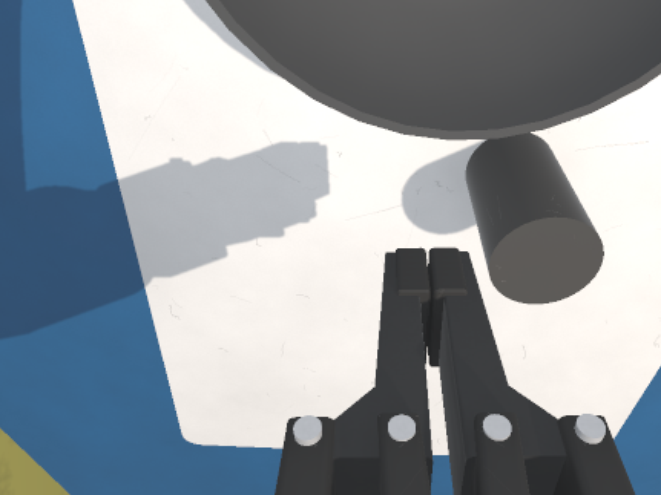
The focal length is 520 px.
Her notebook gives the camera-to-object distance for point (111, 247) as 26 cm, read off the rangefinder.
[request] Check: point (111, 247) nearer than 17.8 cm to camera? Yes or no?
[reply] no
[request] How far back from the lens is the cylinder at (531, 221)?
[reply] 15.7 cm
